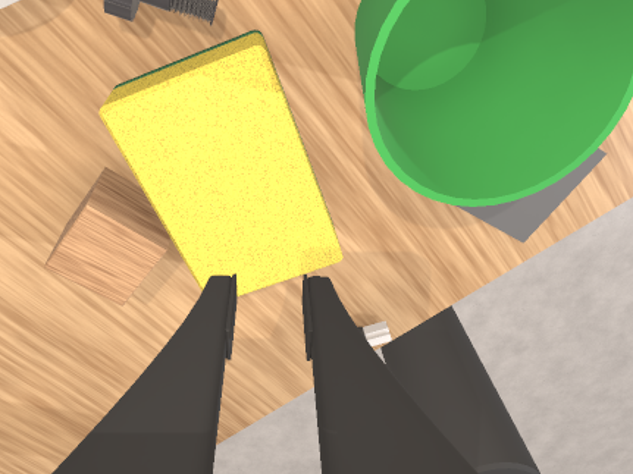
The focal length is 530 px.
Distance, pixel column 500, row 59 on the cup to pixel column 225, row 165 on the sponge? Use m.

0.129

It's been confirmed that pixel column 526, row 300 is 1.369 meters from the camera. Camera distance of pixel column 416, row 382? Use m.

0.495

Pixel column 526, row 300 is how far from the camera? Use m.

1.369

